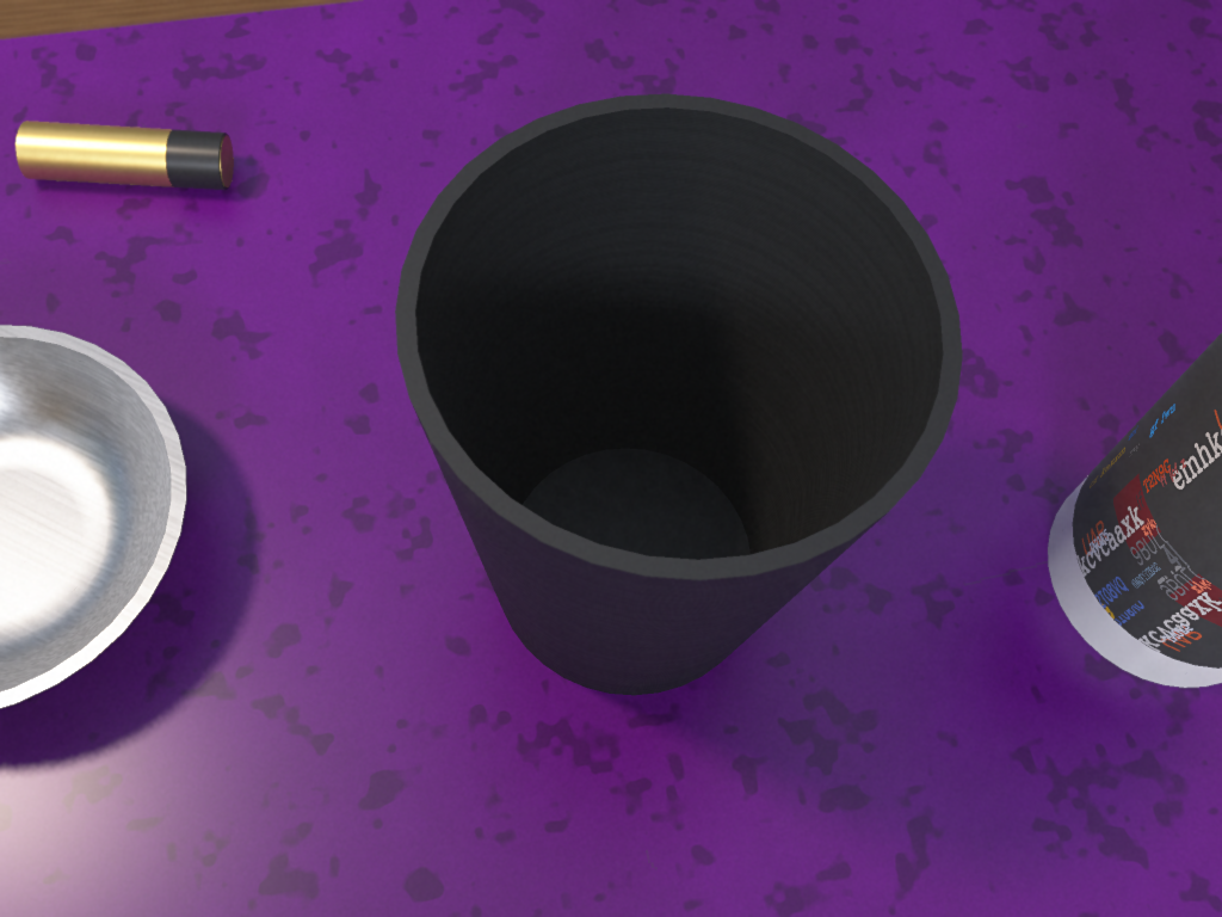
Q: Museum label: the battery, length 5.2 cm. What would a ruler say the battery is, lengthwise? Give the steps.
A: Actual span ≈ 5.2 cm (your figure)
Answer: 5.2 cm
